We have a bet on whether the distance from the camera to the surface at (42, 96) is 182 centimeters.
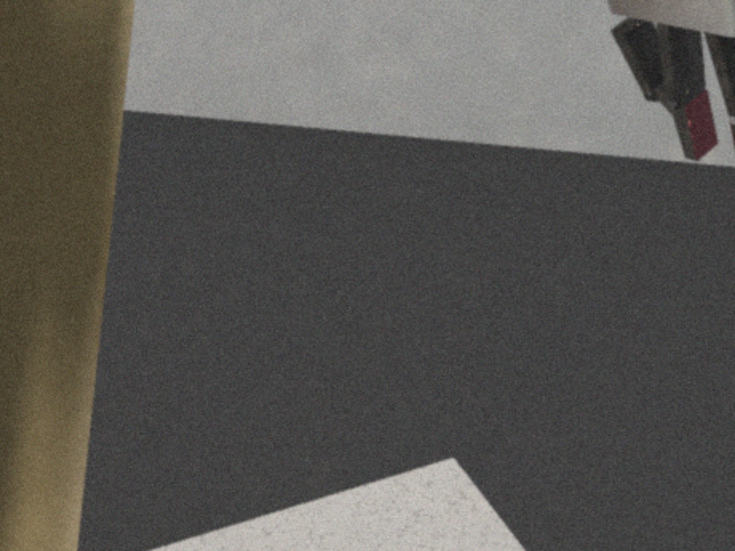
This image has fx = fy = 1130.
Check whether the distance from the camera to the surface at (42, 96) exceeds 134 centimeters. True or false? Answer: false
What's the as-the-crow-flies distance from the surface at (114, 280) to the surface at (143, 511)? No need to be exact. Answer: 72 centimeters
